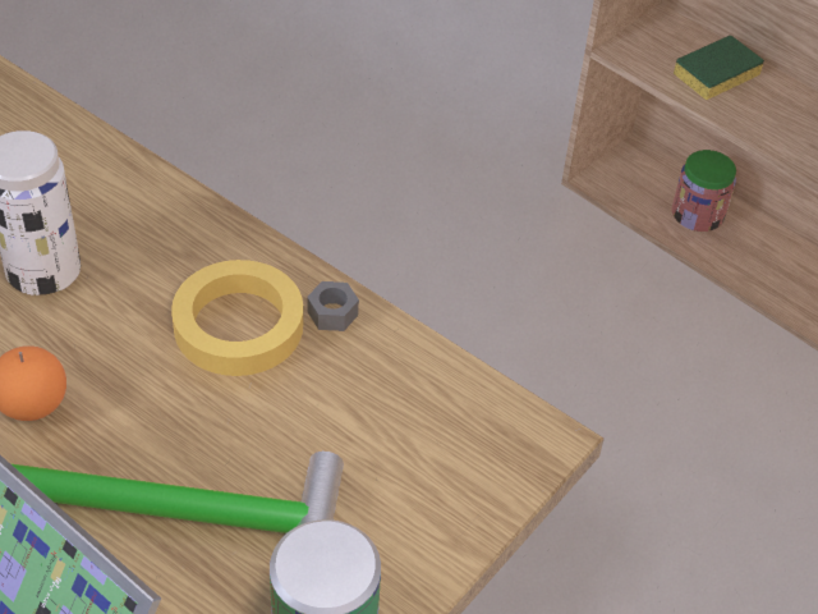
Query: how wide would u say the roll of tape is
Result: 4.2 in
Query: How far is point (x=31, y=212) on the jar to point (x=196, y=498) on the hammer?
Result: 10.8 in
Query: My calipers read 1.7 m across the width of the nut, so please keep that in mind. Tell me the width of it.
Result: That 1.7 m doesn't fit this picture. I'd estimate 1.7 in.
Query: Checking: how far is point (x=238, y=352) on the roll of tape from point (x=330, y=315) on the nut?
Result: 3.4 in
